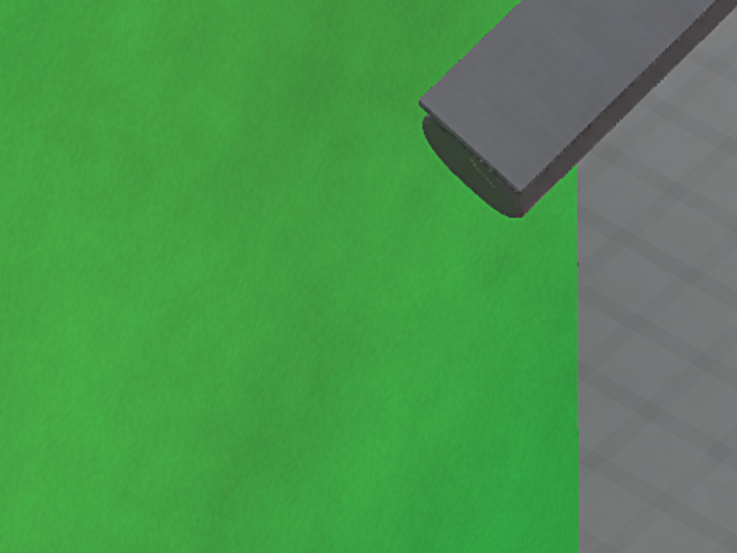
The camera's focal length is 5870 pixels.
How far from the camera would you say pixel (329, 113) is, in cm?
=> Pixel (329, 113) is at a depth of 63.8 cm.
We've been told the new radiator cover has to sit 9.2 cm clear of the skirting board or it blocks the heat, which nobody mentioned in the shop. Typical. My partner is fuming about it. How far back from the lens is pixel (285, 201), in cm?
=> In camera coordinates, pixel (285, 201) has a depth of 63.6 cm.
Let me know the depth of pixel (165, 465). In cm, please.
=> Along the camera's viewing axis, pixel (165, 465) is 63.3 cm out.
